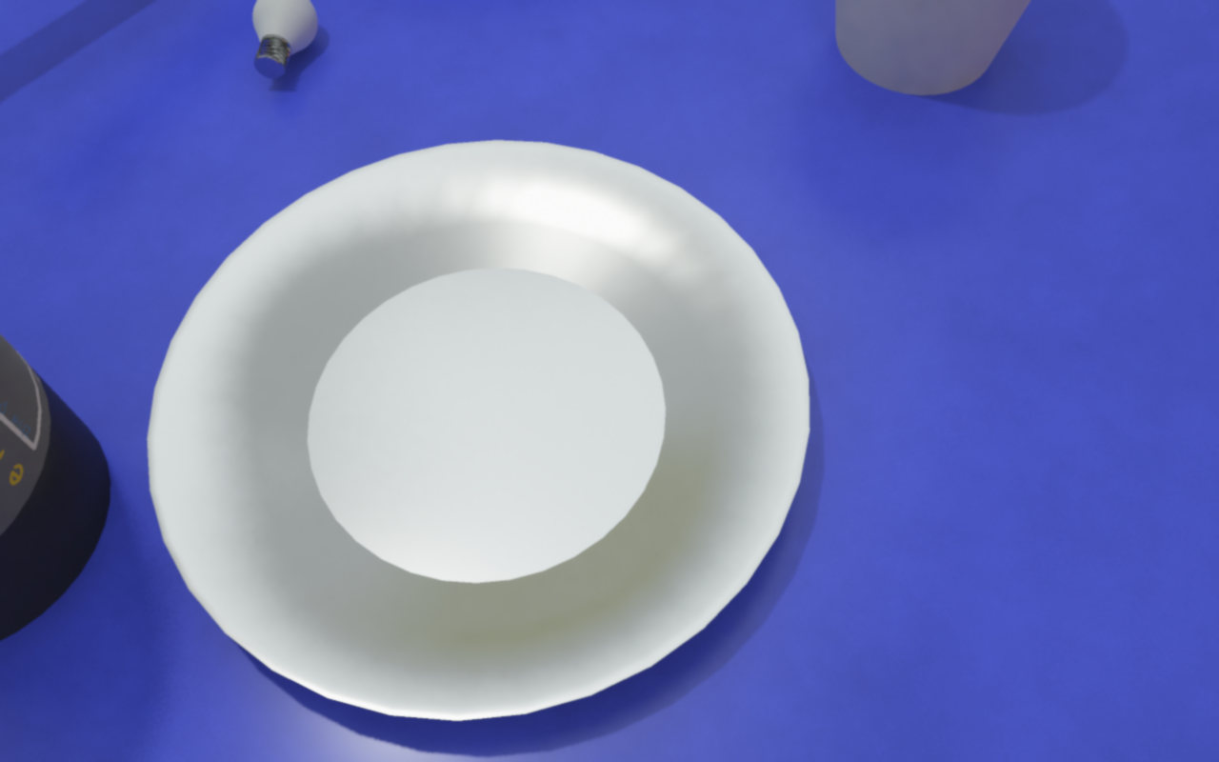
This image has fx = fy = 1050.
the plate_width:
19.6cm
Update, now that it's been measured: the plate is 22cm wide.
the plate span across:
22cm
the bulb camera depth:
45.5cm
